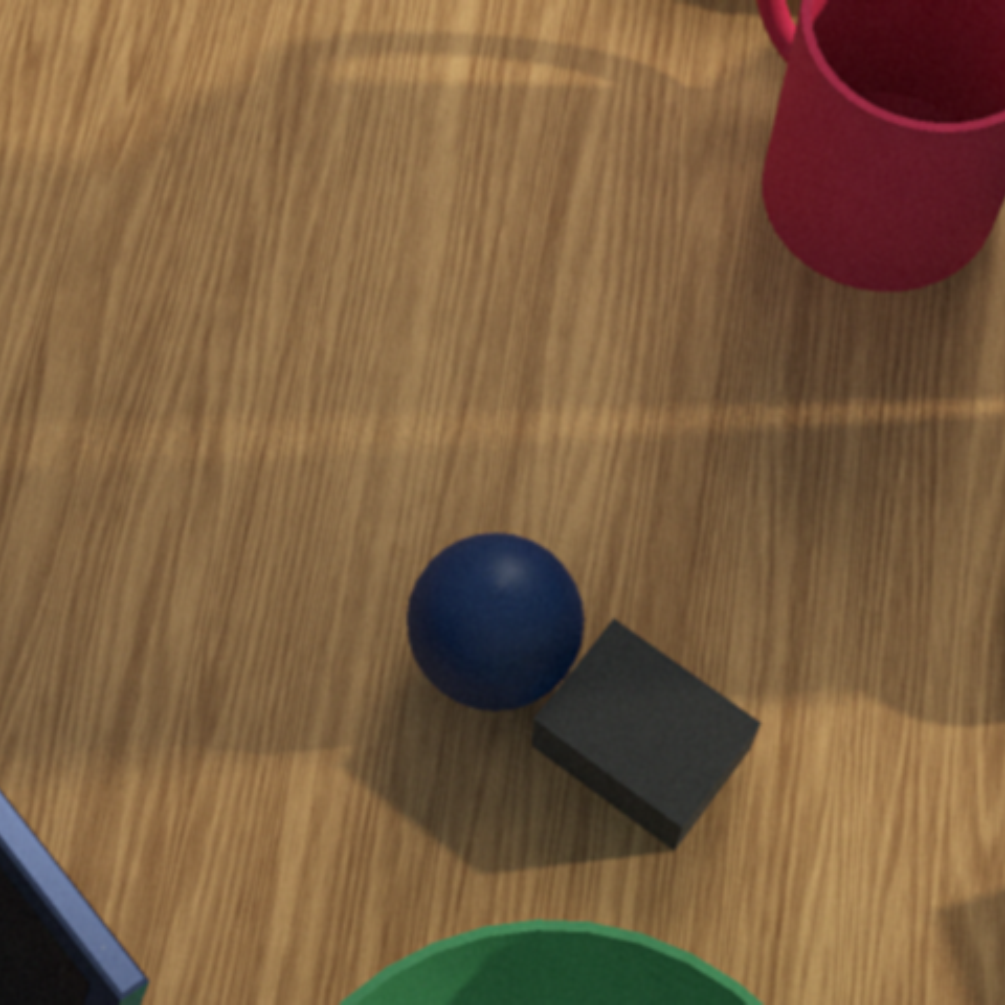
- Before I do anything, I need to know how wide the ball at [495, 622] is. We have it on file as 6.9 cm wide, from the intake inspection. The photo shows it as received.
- 6.9 cm
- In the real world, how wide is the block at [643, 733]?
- 7.3 cm
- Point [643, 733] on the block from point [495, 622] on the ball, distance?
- 7.5 cm
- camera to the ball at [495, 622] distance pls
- 80.5 cm
